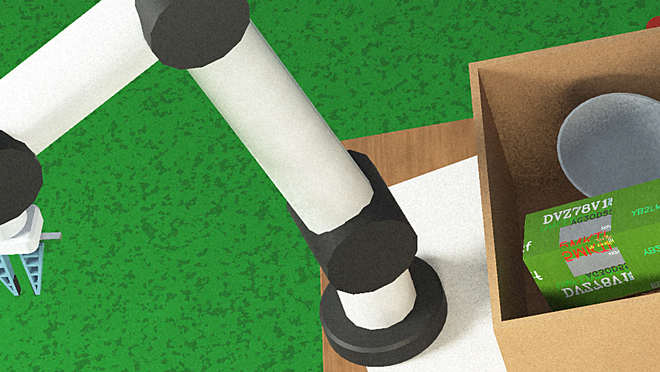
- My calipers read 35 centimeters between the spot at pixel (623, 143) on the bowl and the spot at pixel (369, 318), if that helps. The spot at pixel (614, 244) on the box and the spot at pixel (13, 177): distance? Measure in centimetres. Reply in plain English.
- Straight line: 65 centimeters.
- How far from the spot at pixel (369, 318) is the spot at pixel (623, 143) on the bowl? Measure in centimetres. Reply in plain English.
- The stated value is 35 centimeters.
